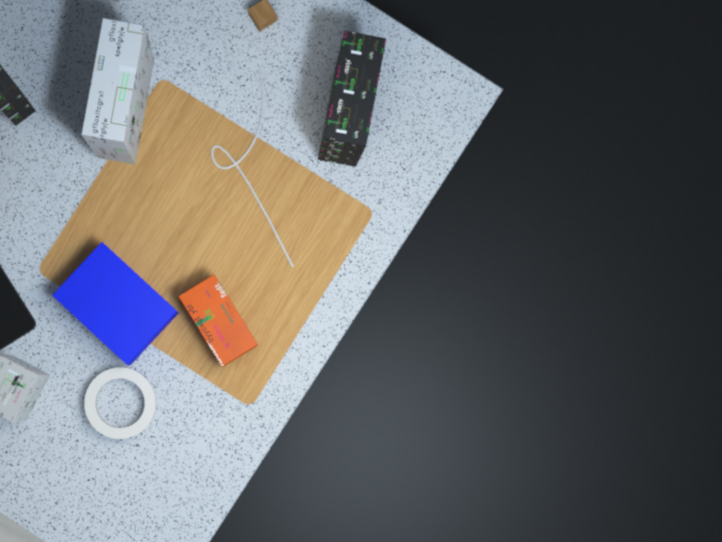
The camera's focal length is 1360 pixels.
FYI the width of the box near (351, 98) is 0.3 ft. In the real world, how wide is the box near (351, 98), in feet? 0.3
